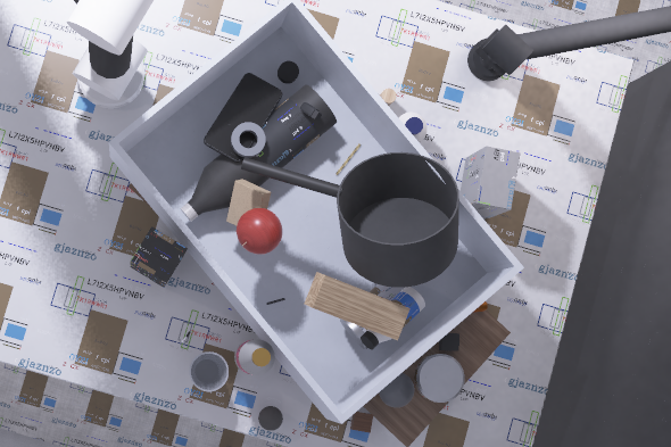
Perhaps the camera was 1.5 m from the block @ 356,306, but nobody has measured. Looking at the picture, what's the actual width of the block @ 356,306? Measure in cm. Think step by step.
Depth ≈ 280.7 cm
Endpoints: (350, 322), (363, 290)
Size in the image = √((363 − 350)² + (322 − 290)²) = 35 px
Focal length ≈ 1700 px
Real size = depth × size in the image / focal length = 280.7 × 35 / 1700 = 5.8 cm
